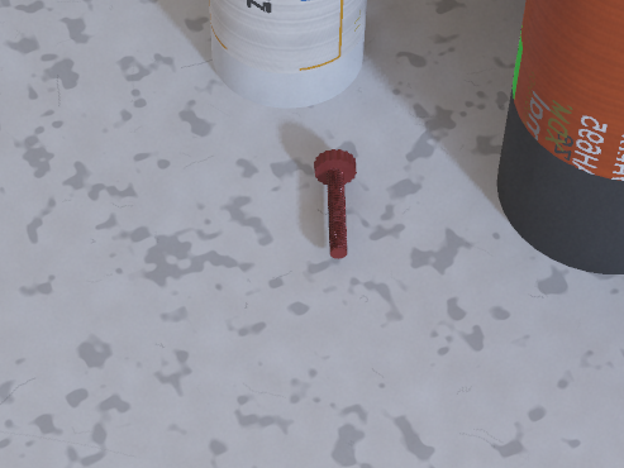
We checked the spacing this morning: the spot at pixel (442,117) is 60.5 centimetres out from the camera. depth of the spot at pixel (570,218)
The depth is 54.3 centimetres.
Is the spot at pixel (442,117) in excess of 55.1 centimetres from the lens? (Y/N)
Y
